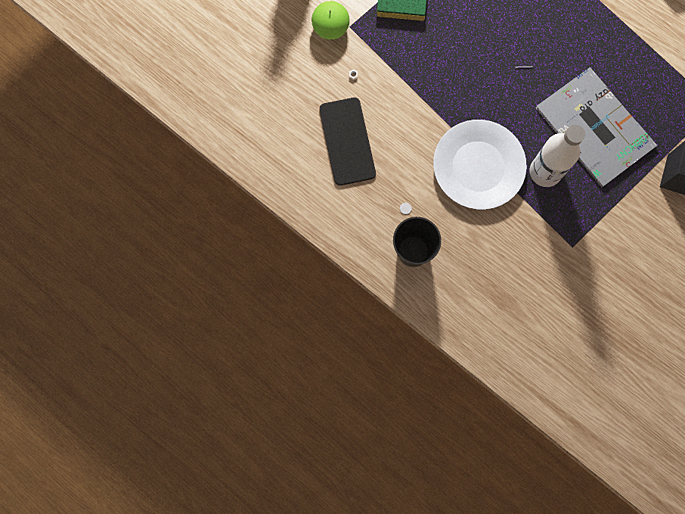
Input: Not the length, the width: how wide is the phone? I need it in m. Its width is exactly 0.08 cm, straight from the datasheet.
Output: I think there's been a mix-up: it looks like 0.08 m, not 0.08 cm.
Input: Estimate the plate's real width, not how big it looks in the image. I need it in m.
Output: 0.17 m
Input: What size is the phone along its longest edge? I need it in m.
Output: 0.16 m
